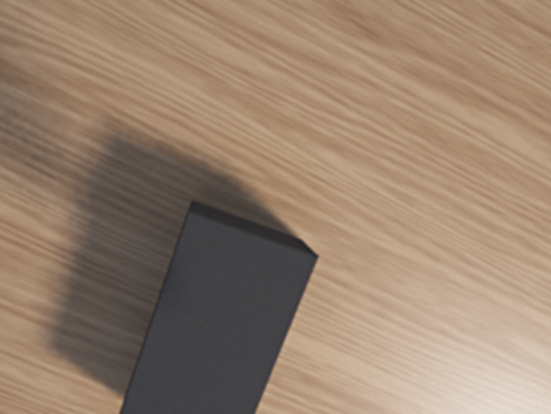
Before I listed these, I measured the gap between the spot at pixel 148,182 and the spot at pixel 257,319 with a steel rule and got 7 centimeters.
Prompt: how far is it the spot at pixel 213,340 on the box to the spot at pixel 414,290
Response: about 9 centimeters

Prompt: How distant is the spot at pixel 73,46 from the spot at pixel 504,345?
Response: about 21 centimeters

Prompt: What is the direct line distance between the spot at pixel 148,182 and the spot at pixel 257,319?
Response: 7 centimeters

